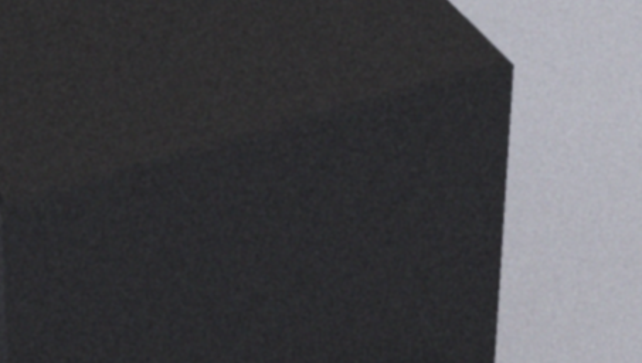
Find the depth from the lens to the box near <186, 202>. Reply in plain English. Along the camera's viewing axis, the box near <186, 202> is 48.7 cm out.
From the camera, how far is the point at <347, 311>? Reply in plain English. Along the camera's viewing axis, the point at <347, 311> is 51.3 cm out.
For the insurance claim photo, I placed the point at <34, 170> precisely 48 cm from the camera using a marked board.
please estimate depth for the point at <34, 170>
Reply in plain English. Seen from the camera, the point at <34, 170> lies at a depth of 48 cm.
